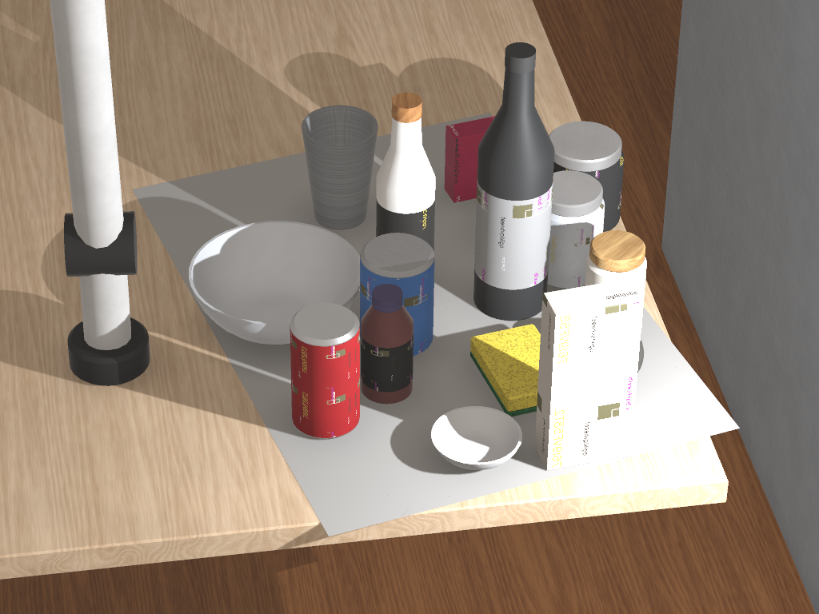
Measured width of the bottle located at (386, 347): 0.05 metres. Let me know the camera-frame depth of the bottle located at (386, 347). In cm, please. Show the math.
Real span ≈ 5.0 cm (from the question)
Edges: (361, 343), (413, 343)
Span in the image = 413 − 361 = 52 px
Focal length ≈ 2600 px
Depth = focal length × real span / span in the image = 2600 × 5.0 / 52 = 250.0 cm
